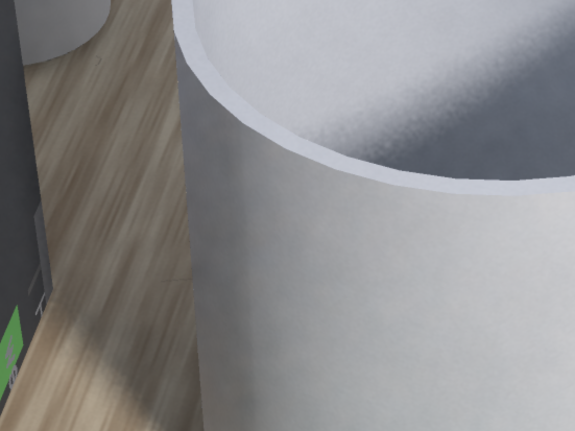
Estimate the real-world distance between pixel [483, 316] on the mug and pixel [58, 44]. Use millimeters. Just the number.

180

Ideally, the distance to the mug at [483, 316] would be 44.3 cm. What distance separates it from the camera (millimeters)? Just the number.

267

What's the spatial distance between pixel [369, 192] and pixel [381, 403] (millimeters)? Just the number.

38

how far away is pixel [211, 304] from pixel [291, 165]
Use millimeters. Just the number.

45

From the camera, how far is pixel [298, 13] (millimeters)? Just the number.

329

